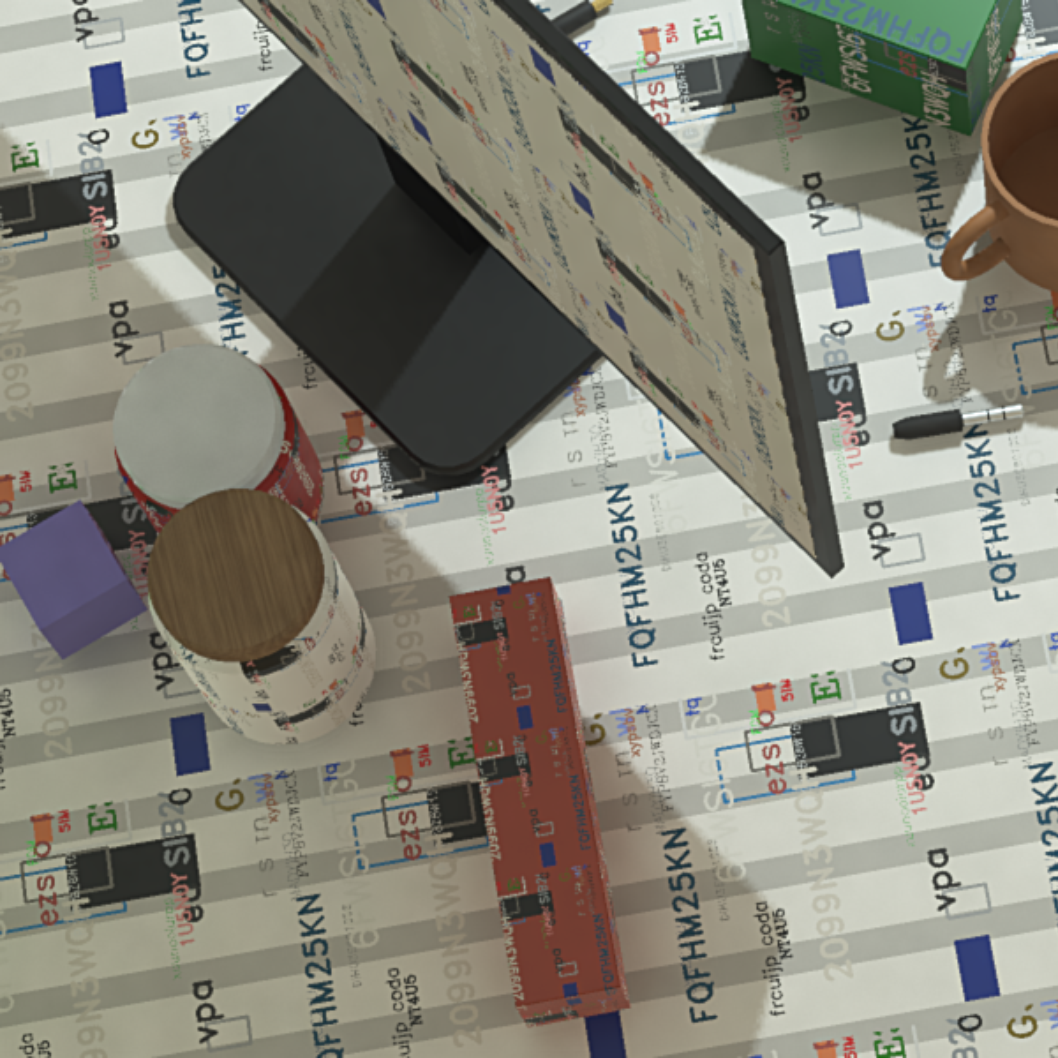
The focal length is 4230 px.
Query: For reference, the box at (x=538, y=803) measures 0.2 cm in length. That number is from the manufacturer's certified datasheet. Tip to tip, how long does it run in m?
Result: That 0.2 cm doesn't fit this picture. I'd estimate 0.2m.
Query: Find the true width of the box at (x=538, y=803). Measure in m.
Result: 0.05m.
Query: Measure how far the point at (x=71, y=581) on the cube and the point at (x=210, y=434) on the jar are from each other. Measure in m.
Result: 0.11m.
